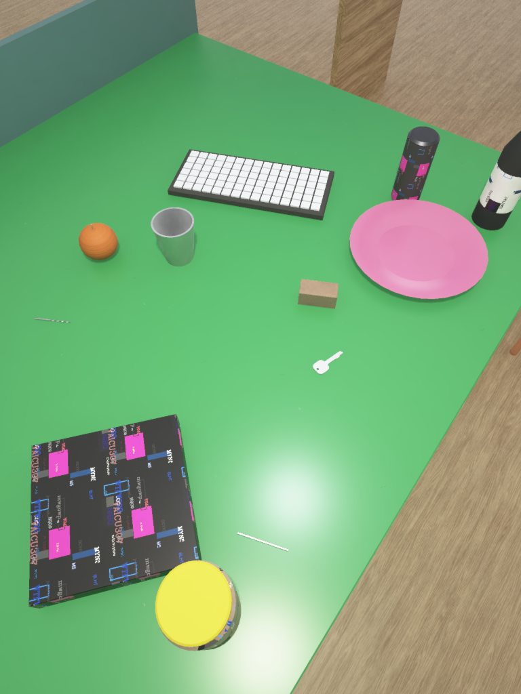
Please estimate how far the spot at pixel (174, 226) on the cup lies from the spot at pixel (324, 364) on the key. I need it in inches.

Approximately 13.8 in.

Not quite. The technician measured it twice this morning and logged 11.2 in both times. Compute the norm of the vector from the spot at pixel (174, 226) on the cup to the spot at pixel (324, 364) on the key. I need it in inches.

The answer is 11.2 in.

